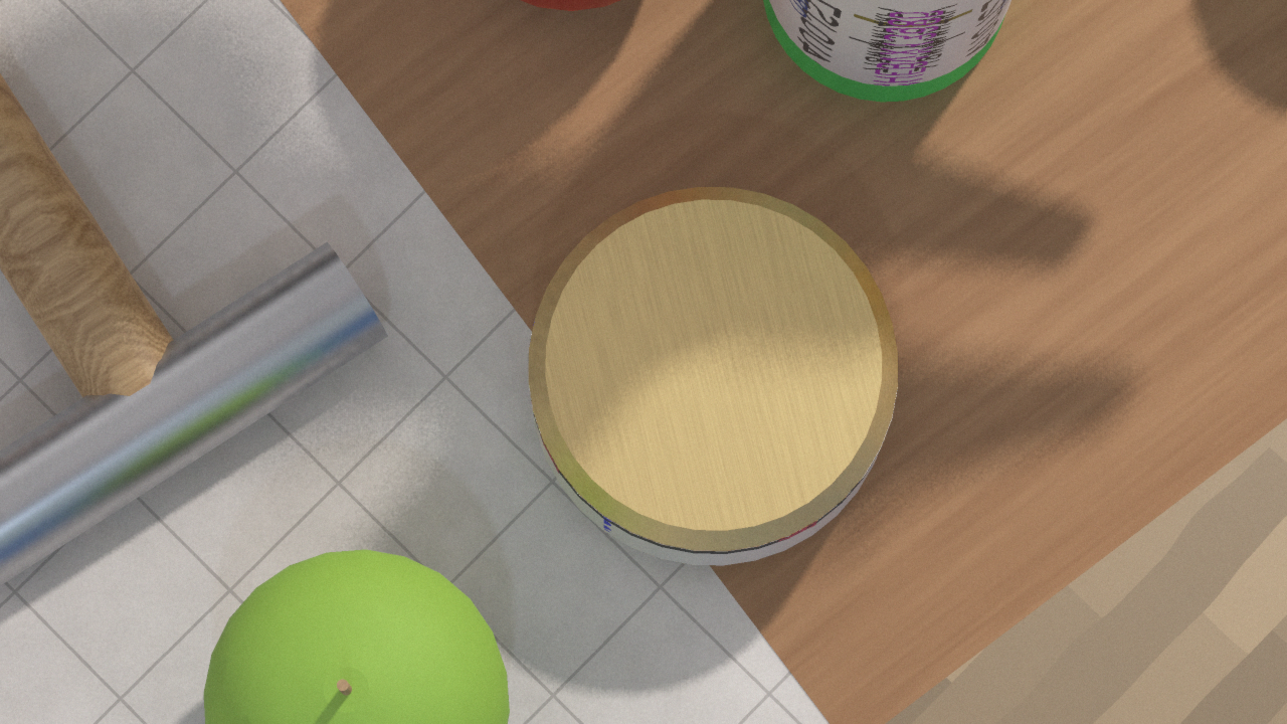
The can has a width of 84 millimeters.
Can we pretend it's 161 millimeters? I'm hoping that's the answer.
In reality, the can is 84 millimeters wide.
